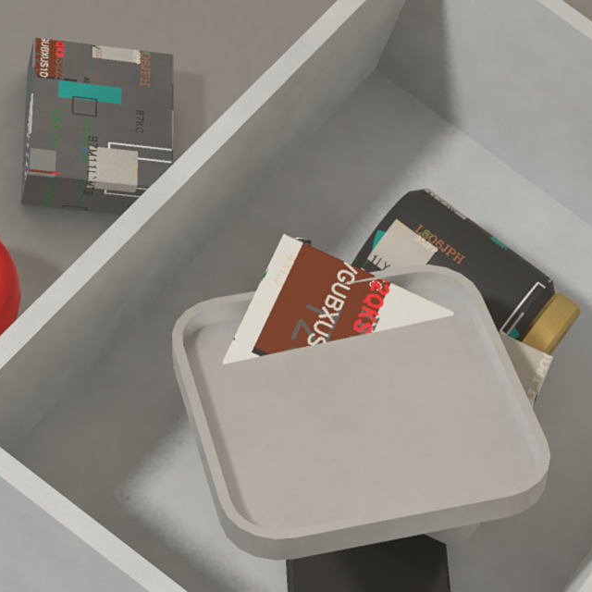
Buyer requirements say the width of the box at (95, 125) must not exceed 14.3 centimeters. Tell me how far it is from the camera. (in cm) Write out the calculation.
Real size ≈ 7.2 cm
Endpoints: (25, 120), (172, 135)
Size in pixels = sqrt((172 - 25)^2 + (135 - 120)^2) = 148 px
Focal length ≈ 2110 px
Distance from the camera = focal length * real size / size in pixels = 2110 * 7.2 / 148 = 102.6 cm
